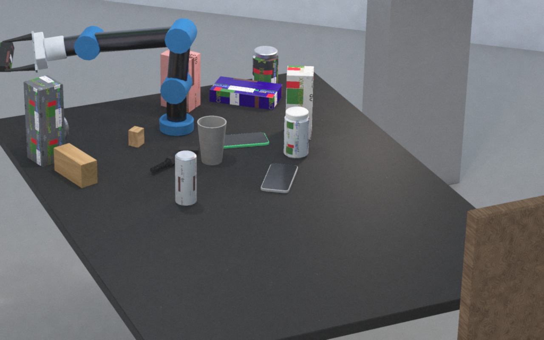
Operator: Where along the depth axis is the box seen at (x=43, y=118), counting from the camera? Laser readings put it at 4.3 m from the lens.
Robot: 4.3 m.
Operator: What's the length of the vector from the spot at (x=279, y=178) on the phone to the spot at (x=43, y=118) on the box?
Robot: I get 0.62 m.
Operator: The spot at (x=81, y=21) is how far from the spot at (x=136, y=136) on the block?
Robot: Straight line: 3.18 m.
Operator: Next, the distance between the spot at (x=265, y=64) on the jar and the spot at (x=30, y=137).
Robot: Straight line: 0.77 m.
